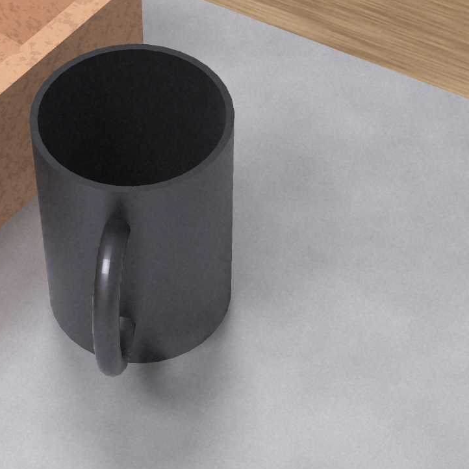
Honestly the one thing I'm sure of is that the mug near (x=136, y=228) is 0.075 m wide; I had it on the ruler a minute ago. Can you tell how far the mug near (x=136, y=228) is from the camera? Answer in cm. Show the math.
Real span ~ 7.5 cm (given)
Edge pixels: (41, 219), (232, 197)
Span in pixels = sqrt((232 - 41)**2 + (219 - 197)**2) = 192 px
Focal length ~ 1700 px
Depth = focal length * real span / span in pixels = 1700 * 7.5 / 192 = 66.4 cm
